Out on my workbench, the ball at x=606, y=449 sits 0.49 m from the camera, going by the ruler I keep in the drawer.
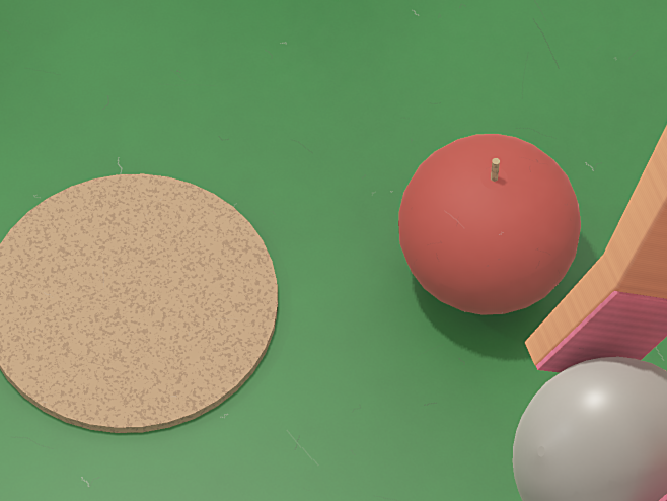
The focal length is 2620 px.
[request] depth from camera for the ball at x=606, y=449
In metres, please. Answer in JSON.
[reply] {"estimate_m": 0.49}
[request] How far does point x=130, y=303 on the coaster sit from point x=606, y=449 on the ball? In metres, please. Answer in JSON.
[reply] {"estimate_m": 0.432}
